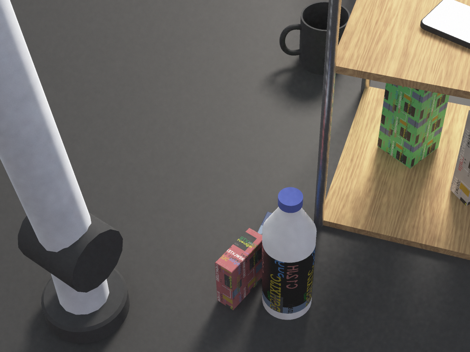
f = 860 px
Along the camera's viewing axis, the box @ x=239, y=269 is 1121 mm out.
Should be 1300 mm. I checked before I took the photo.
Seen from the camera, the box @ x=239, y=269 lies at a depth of 1300 mm.
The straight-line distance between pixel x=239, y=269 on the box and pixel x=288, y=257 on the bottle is 105 mm.
